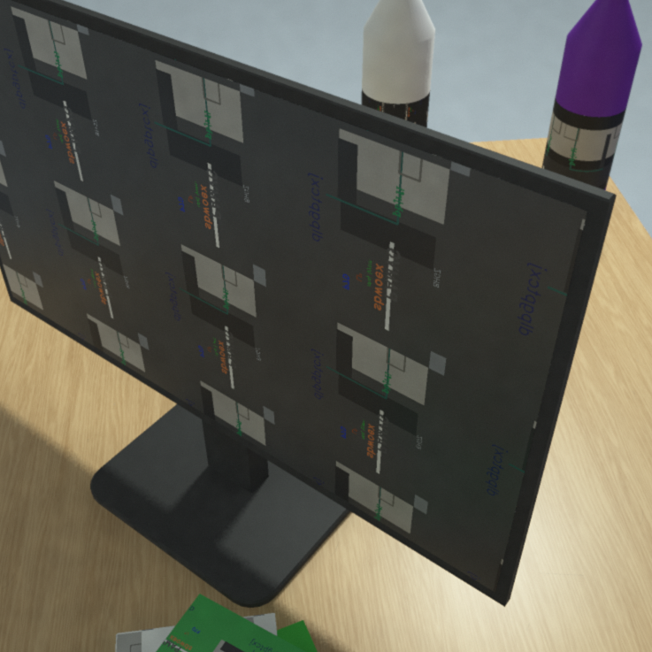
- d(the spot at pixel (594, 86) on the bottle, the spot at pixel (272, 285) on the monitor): 61.5 centimeters
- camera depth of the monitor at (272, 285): 58.6 centimeters
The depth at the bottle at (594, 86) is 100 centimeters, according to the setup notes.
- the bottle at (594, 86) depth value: 100 centimeters
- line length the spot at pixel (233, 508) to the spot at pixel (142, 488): 8.9 centimeters
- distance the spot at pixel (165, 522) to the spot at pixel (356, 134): 44.7 centimeters
